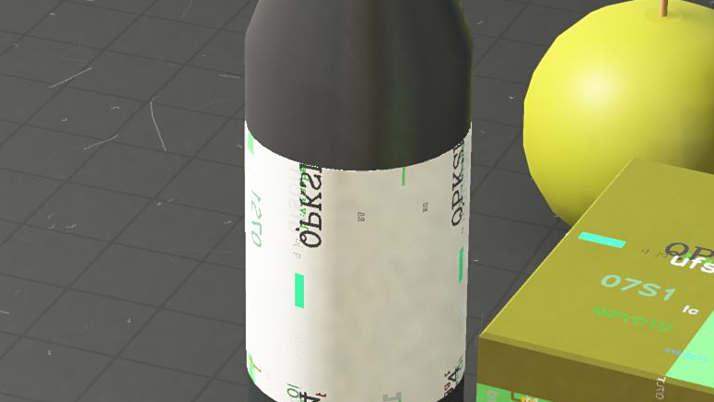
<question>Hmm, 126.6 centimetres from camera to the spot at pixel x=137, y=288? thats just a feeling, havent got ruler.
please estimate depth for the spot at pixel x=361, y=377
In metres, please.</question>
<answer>About 0.882 meters.</answer>
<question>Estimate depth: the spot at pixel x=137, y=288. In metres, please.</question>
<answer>About 1.029 meters.</answer>
